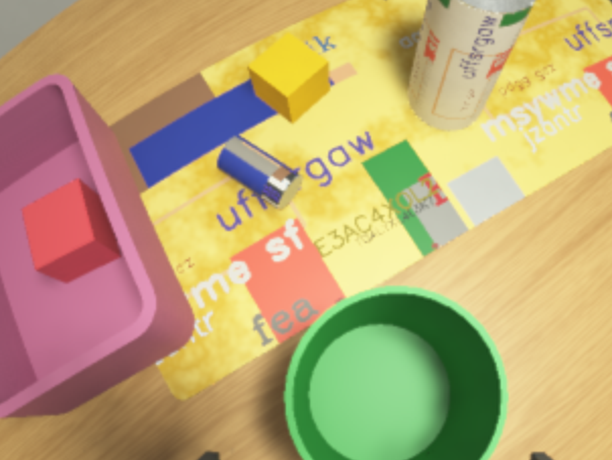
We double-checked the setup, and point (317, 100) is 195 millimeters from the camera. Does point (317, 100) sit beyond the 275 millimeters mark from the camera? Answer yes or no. No
